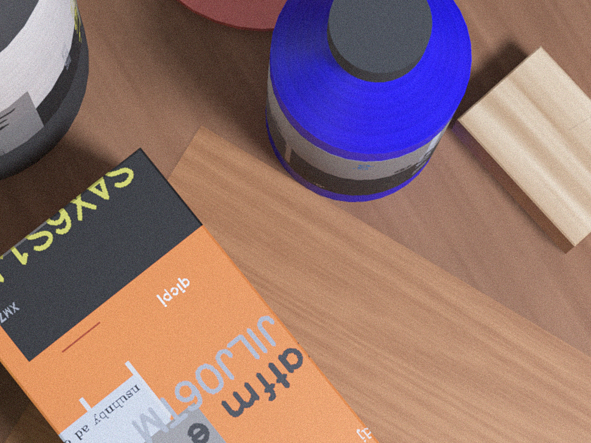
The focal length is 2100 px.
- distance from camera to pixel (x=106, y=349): 26.1 inches
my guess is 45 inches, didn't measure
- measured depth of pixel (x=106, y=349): 26.1 inches
